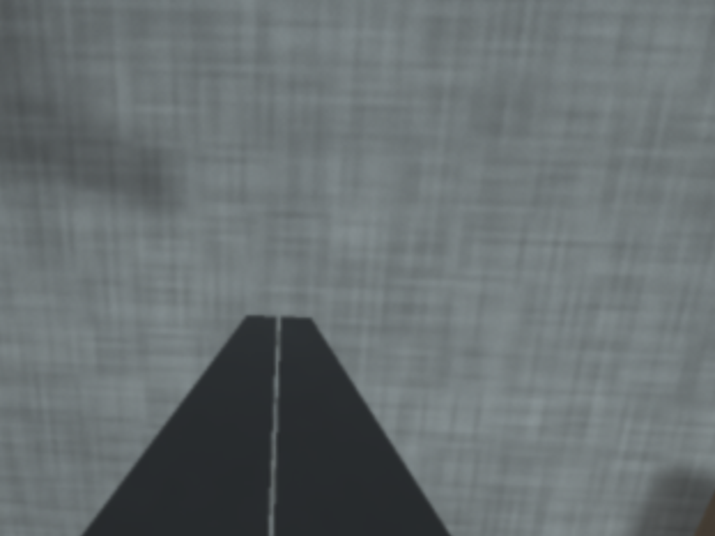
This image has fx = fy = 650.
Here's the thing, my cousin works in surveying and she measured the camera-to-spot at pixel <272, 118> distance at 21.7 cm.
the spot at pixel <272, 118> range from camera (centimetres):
21.7
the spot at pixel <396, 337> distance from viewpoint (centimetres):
24.3
